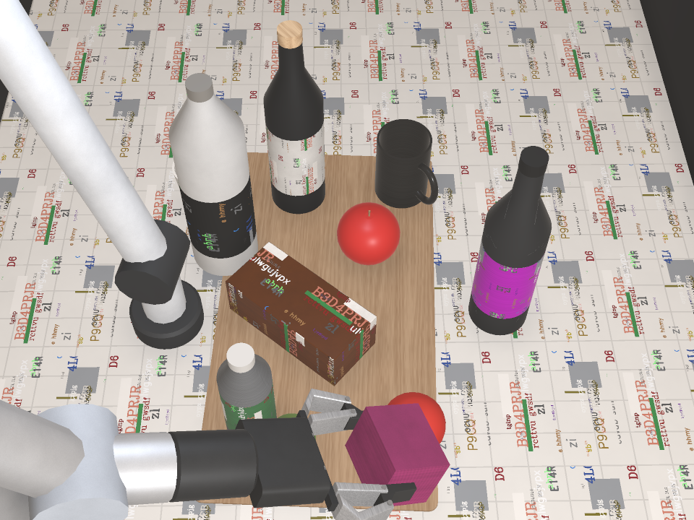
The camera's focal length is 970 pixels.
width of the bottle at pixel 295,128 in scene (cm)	7.4
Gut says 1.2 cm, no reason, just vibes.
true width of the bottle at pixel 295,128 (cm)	7.4
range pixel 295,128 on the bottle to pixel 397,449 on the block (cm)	52.7
